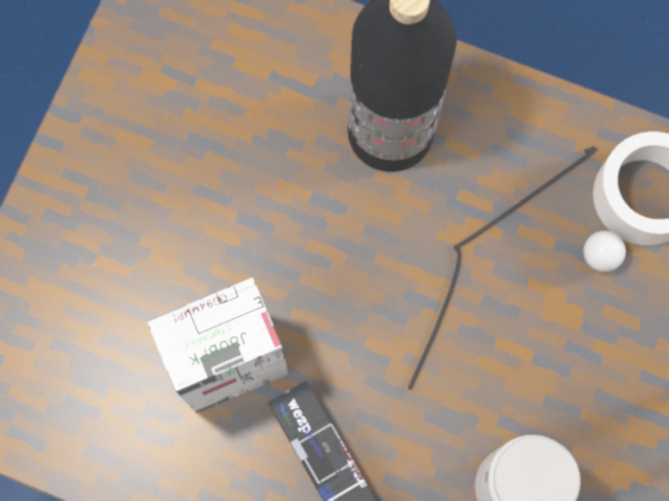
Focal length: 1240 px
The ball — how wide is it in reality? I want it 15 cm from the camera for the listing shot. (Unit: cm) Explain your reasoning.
Depth ≈ 119.6 cm
Opposite edges: (583, 251), (624, 251)
Span in the image = 624 − 583 = 41 px
Real span = depth × span in the image / focal length = 119.6 × 41 / 1240 = 4.0 cm
